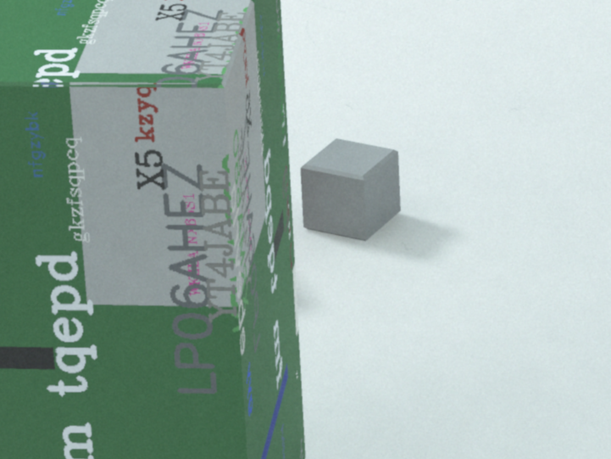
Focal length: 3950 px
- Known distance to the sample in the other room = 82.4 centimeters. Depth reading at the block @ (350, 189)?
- 118.7 centimeters
